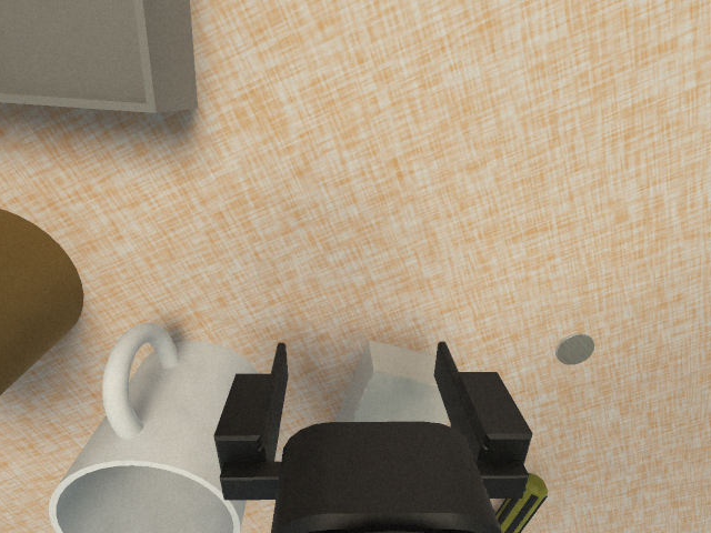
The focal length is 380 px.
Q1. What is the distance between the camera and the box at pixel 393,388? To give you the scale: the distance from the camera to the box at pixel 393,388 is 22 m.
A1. It looks closer to 21.5 centimeters, so I'd double-check that 22 m.

